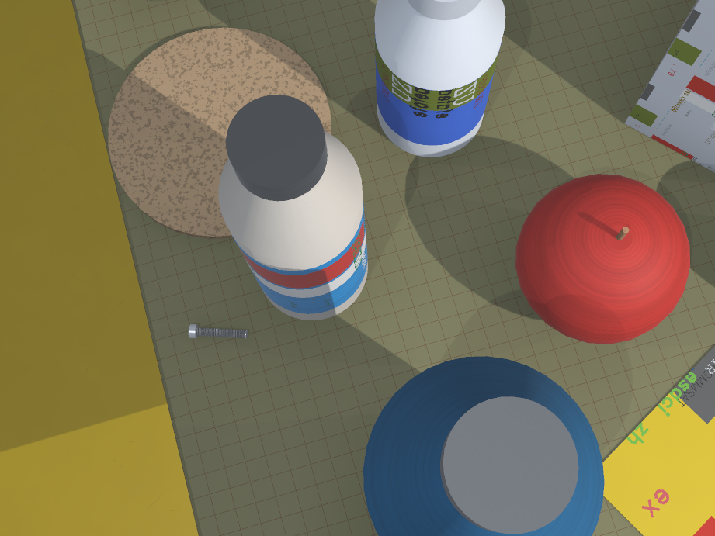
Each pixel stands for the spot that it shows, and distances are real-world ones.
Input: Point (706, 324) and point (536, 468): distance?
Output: 24.5 centimeters
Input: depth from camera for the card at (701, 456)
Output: 41.3 centimeters
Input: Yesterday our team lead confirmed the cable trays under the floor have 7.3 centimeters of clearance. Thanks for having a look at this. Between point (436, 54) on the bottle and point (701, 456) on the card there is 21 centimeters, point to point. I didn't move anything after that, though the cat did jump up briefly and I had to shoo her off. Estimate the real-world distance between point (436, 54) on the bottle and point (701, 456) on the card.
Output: 21 centimeters
